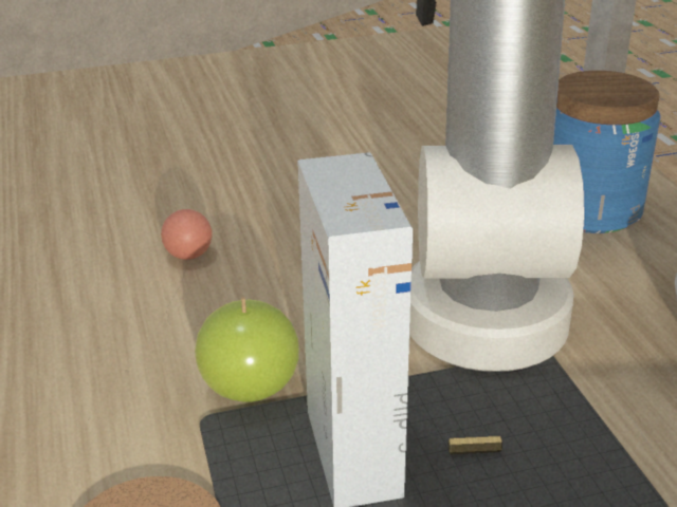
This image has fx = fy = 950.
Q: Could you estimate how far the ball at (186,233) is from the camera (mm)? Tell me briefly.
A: Roughly 736mm from the viewpoint.
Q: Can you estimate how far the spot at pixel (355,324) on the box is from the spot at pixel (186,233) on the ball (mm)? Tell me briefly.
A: Roughly 302mm in a straight line.
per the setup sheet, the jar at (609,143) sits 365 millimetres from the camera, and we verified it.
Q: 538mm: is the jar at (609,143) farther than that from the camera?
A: No
